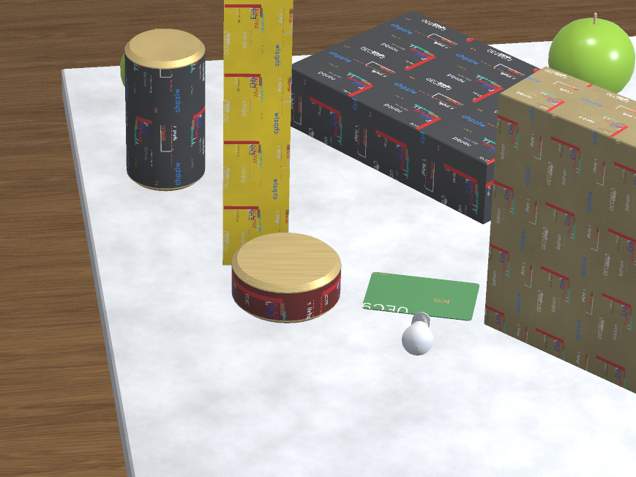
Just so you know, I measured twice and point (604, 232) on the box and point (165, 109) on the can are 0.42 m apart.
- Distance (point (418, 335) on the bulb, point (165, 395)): 0.2 m
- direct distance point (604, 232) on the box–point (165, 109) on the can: 0.42 m
